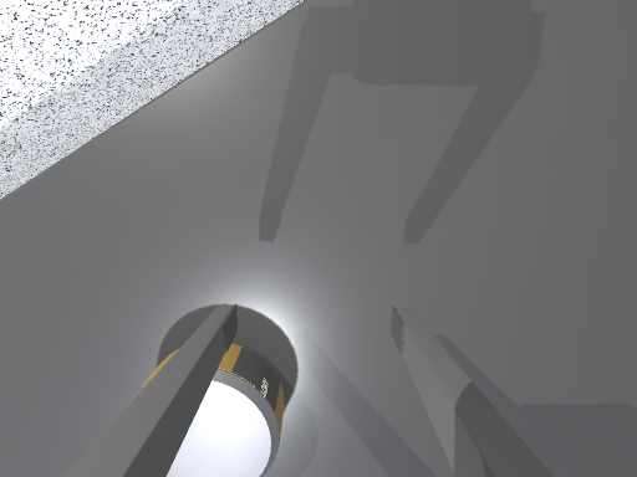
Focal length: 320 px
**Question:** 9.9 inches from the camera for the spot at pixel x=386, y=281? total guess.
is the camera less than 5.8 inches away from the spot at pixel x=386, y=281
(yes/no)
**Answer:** no

